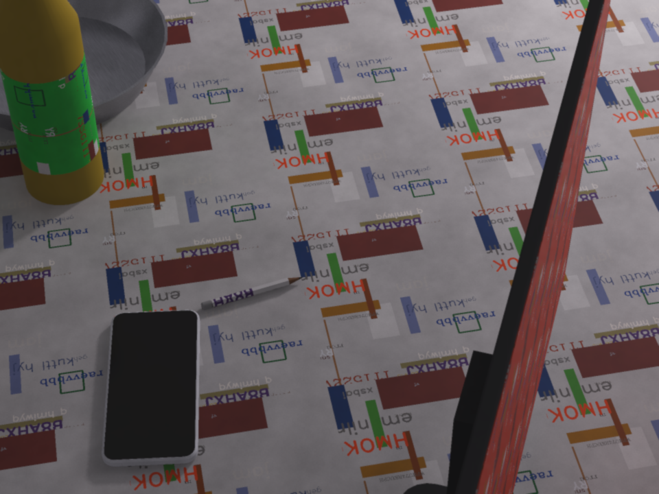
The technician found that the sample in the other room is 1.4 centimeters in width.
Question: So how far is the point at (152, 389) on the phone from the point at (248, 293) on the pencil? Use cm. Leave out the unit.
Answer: 13.3

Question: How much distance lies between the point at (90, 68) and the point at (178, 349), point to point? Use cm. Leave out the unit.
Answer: 40.3

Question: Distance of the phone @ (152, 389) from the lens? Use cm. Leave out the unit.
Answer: 120

